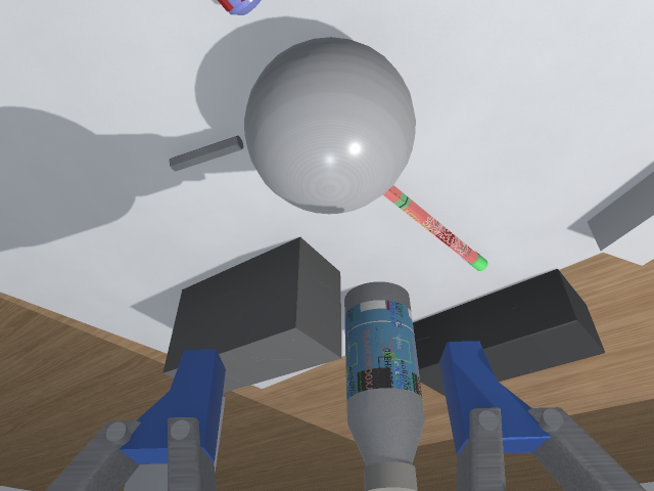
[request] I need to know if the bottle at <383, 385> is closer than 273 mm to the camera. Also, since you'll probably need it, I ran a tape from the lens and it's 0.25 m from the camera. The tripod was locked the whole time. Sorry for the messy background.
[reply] yes
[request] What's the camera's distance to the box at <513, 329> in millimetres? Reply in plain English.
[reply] The camera is 279 mm from the box at <513, 329>.
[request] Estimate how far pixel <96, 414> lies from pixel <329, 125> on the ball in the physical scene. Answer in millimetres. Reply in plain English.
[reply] Straight line: 2418 mm.
